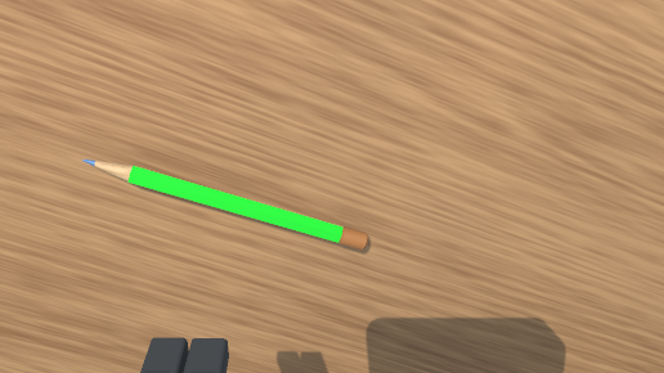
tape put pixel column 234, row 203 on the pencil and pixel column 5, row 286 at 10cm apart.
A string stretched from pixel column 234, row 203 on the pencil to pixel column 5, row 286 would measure 10cm.
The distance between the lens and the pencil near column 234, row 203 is 18cm.
